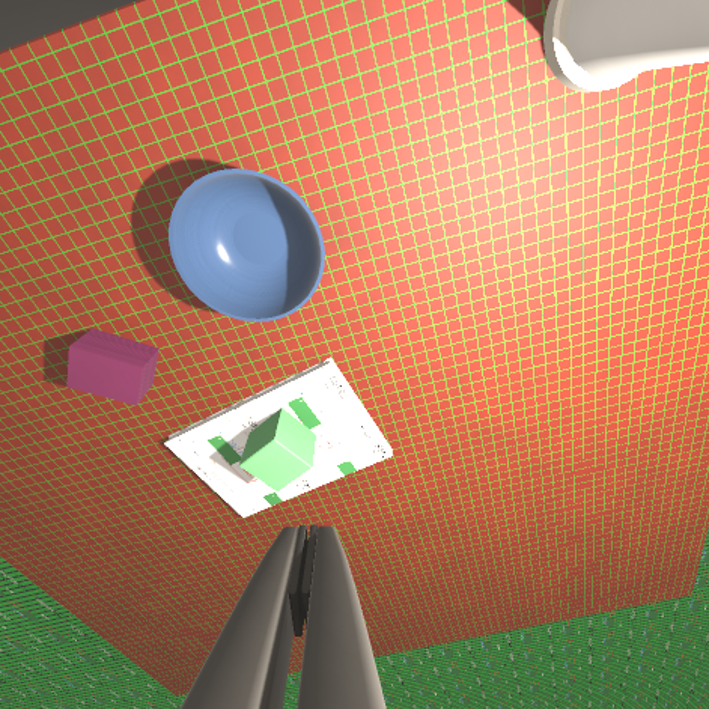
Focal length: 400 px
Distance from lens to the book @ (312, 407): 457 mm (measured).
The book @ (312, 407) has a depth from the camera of 457 mm.
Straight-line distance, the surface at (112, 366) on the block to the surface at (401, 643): 724 mm.
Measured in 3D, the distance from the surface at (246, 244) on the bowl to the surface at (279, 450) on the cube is 207 mm.
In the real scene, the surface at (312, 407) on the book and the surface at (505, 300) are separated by 241 mm, point to point.
